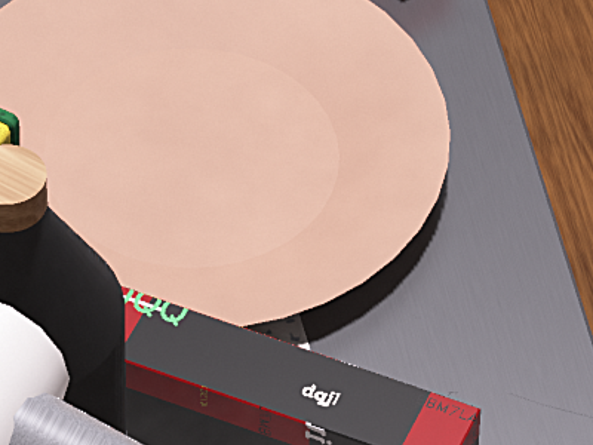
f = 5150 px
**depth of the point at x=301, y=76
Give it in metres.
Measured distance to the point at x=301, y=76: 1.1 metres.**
1.1 metres.

